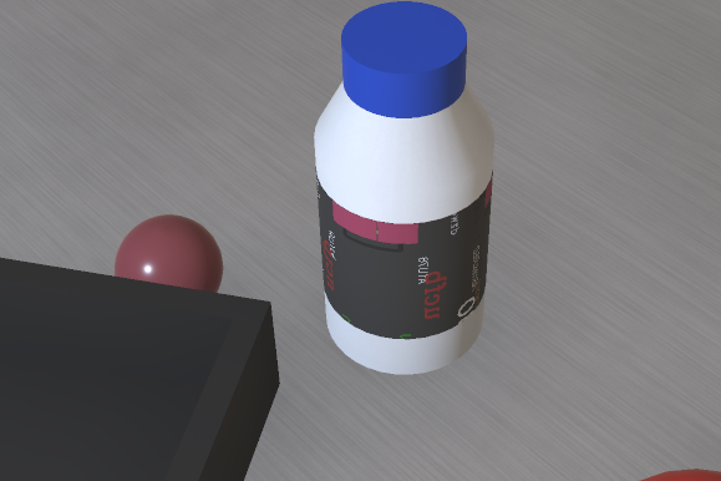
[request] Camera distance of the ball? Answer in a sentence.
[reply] I'd say 32.6 cm.
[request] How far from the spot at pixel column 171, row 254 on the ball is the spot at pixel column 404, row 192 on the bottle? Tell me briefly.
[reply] Straight line: 7.8 cm.
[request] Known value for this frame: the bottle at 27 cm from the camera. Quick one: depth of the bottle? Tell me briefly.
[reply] 27 cm.
